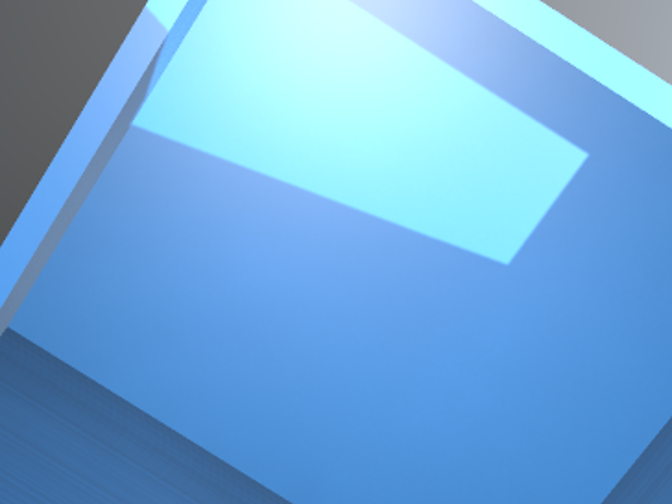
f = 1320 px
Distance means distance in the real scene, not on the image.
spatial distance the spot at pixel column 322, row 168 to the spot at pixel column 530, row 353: 5 cm
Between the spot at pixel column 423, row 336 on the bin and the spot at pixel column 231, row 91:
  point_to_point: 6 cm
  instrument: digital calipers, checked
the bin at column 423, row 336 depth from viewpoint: 26 cm
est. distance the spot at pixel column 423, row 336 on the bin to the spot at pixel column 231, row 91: 6 cm
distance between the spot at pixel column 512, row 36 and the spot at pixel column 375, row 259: 5 cm
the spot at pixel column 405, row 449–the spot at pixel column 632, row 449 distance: 4 cm
